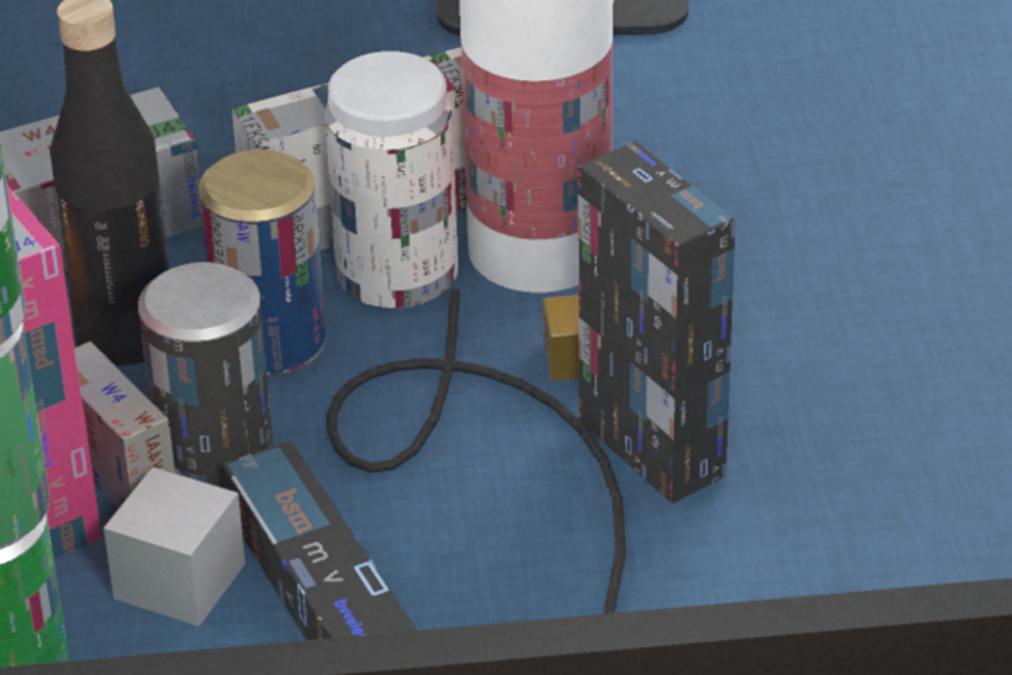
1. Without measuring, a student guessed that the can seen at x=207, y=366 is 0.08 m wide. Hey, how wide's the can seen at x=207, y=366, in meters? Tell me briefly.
0.06 m wide.
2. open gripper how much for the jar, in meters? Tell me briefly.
0.07 m, roughly.
